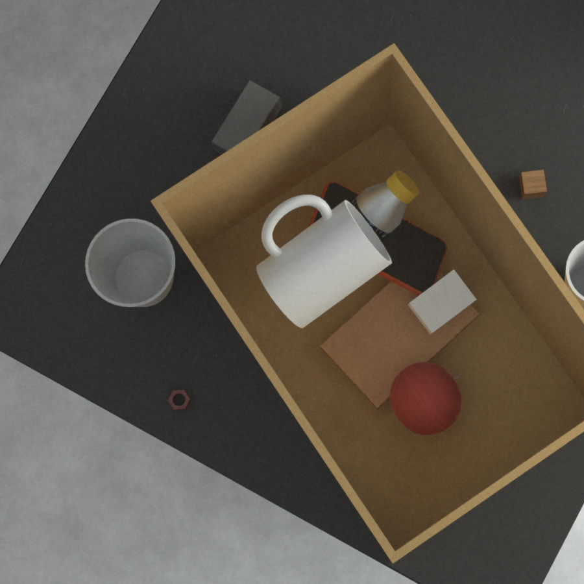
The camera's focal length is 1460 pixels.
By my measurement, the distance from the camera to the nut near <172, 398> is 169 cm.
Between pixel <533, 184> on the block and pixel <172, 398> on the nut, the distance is 49 cm.
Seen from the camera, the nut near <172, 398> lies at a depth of 169 cm.
